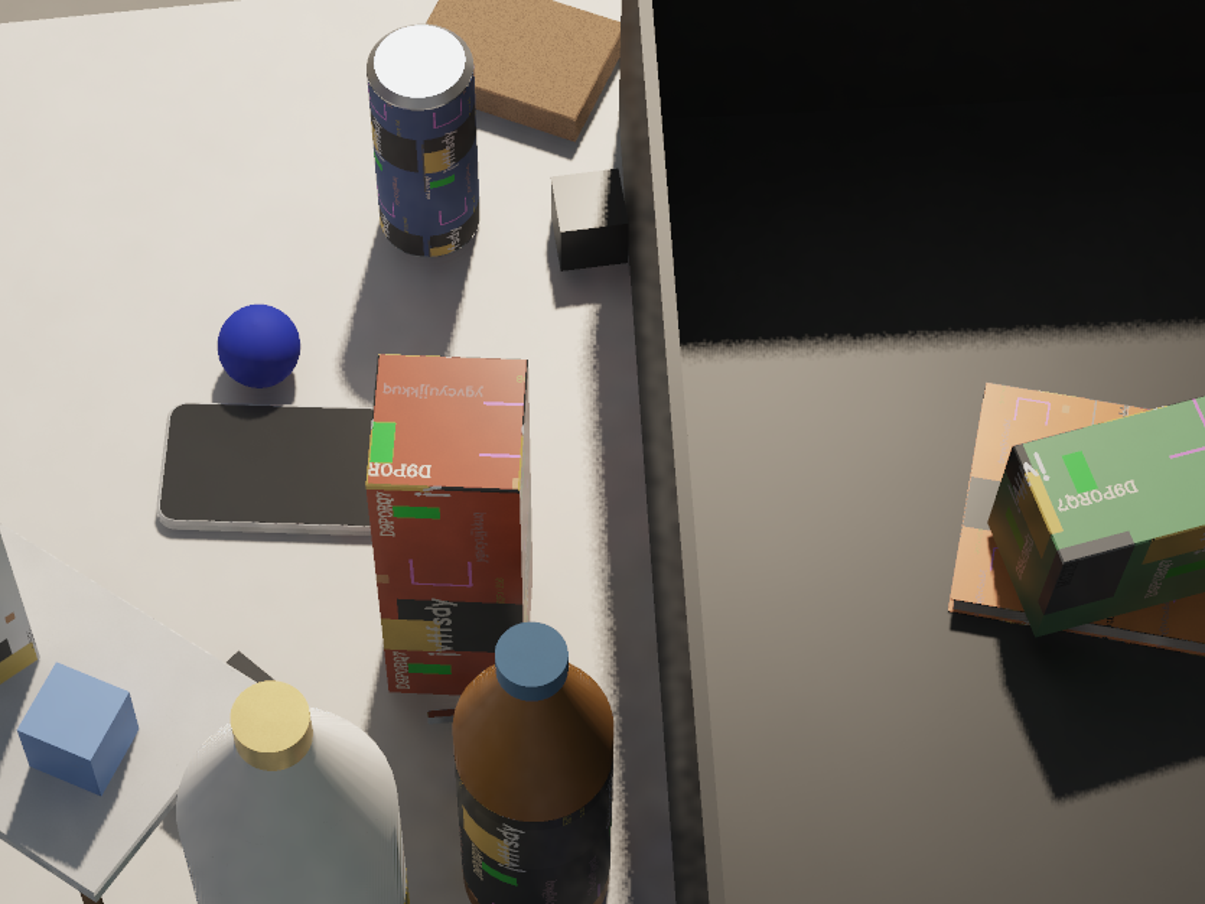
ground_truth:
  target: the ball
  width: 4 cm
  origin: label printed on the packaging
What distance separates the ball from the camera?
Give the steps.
Actual span = 4.0 cm (your figure)
Edge pixels: (217, 346), (299, 346)
Span in pixels = 299 - 217 = 82 px
Focal length ≈ 3100 px
Depth = focal length × actual span / span in pixels = 3100 × 4.0 / 82 = 151.2 cm
